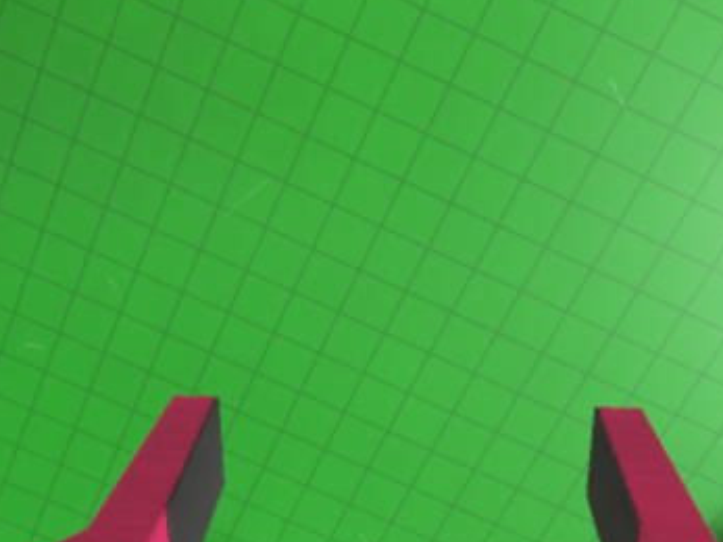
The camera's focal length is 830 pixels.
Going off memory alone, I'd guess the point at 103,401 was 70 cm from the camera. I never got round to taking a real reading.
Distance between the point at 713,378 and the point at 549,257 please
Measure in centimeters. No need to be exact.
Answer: 7 cm
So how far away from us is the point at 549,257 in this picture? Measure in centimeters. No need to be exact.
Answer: 27 cm
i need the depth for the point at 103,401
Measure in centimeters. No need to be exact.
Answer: 31 cm
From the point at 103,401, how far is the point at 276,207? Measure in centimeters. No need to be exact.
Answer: 10 cm
